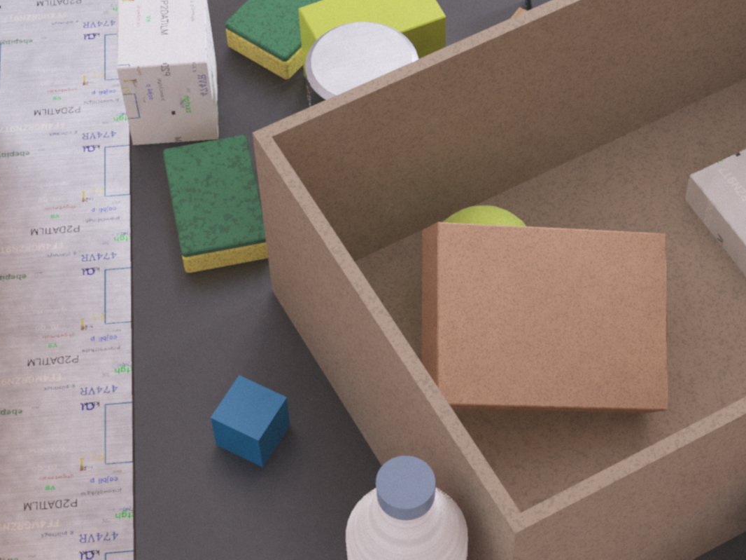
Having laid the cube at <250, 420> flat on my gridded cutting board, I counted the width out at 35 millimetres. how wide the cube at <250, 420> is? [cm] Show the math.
True size ≈ 3.5 cm (from the question)
So the width is 3.5 cm.
